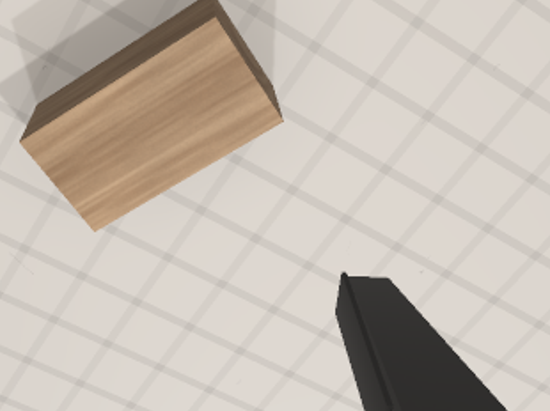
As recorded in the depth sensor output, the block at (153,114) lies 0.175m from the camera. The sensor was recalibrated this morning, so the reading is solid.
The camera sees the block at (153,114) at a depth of 0.175m.
